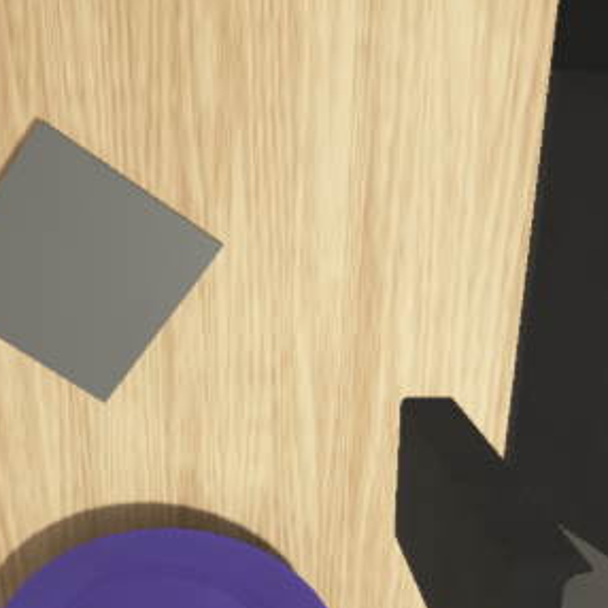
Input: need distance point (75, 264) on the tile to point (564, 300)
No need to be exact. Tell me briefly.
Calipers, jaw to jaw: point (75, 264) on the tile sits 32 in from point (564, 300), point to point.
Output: I get 32 in.
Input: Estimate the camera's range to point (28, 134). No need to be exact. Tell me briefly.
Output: The depth is 10 in.
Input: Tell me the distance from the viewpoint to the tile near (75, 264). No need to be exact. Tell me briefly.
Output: The camera is 10 in from the tile near (75, 264).
